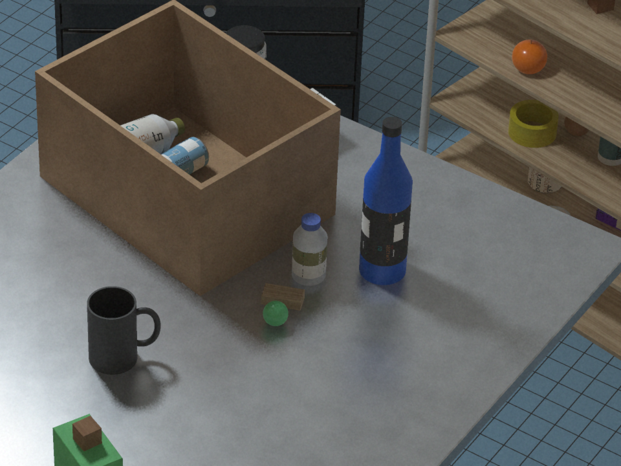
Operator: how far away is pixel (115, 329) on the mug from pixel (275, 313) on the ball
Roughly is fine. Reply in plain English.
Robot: It comes to 0.3 meters.
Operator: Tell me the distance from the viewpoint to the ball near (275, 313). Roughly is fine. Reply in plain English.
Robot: I'd say 4 meters.
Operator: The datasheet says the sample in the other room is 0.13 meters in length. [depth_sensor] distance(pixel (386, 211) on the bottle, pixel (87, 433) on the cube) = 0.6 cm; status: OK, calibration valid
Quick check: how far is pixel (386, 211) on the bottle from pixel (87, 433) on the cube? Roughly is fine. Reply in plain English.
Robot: 0.6 cm can't be right. It looks like about 0.6 meters.
